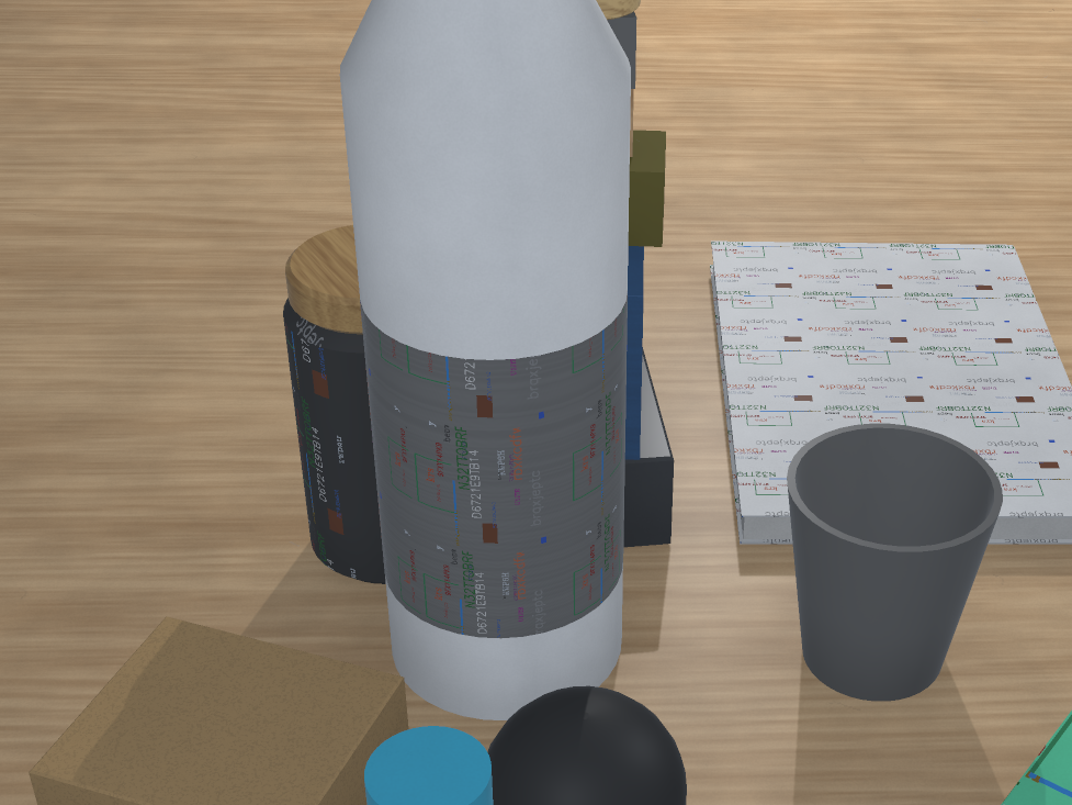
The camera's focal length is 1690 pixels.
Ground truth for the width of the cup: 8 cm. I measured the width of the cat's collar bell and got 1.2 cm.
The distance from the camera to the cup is 70 cm.
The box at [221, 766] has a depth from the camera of 64 cm.
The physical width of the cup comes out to 8 cm.
